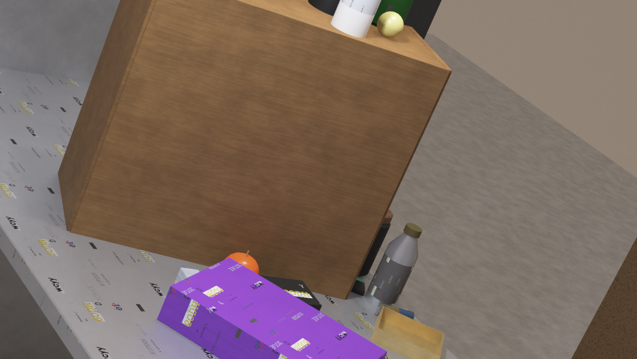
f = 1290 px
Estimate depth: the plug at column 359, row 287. 2.28 m
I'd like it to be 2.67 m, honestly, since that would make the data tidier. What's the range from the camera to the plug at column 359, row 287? 2.28 m
